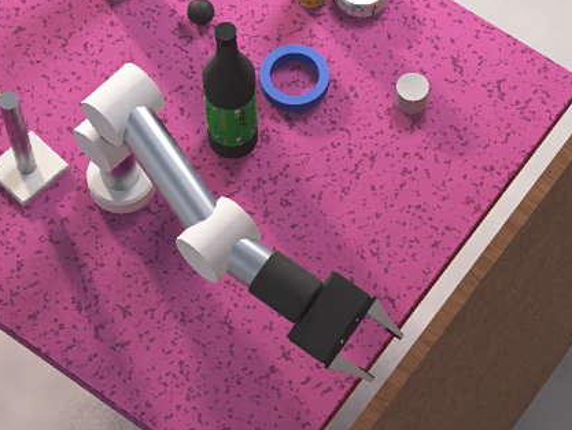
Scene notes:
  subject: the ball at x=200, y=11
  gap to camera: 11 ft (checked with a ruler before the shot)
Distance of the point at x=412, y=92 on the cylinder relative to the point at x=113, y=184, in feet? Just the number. 2
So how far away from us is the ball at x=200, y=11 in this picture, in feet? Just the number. 11
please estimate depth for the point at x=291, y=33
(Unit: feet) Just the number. 11
